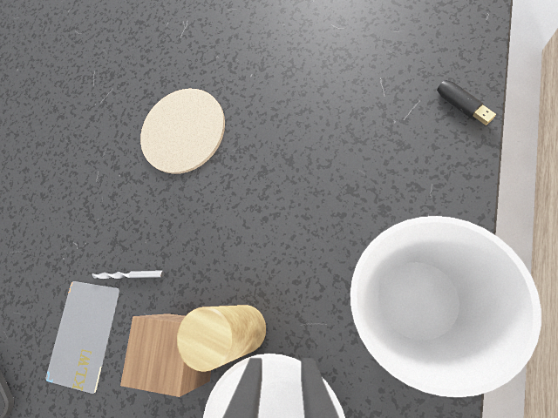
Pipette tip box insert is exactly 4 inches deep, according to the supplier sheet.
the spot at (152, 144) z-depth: 12.8 inches
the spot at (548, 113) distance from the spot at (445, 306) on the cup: 42.3 inches
